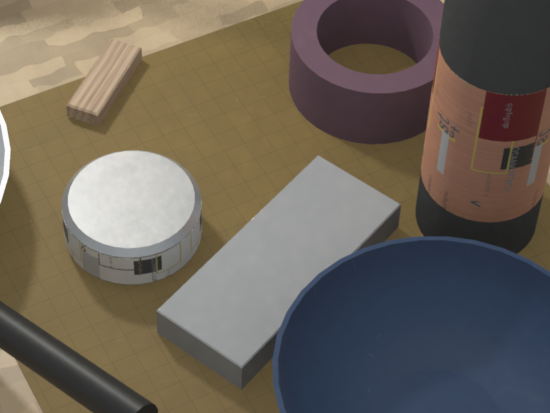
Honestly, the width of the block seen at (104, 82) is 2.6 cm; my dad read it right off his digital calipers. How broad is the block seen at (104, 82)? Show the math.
Real size = 2.6 cm (from the question)
Answer: 2.6 cm
